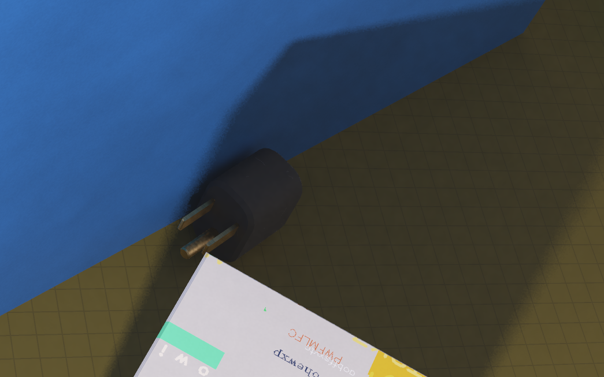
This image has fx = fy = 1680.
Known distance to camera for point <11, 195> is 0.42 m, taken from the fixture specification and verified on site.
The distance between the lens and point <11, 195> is 0.42 m.
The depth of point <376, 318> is 0.53 m.
